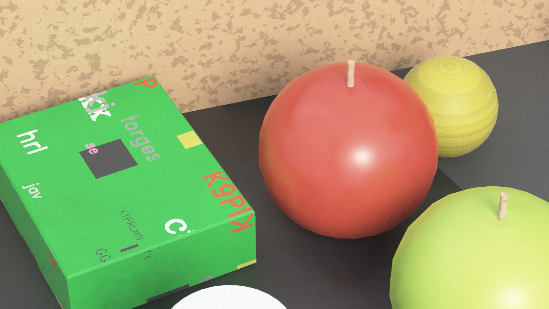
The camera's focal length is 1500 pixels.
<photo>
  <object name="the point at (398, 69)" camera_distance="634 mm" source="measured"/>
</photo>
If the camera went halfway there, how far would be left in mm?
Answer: That would be 317 mm.
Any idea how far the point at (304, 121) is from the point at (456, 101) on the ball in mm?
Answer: It comes to 71 mm.
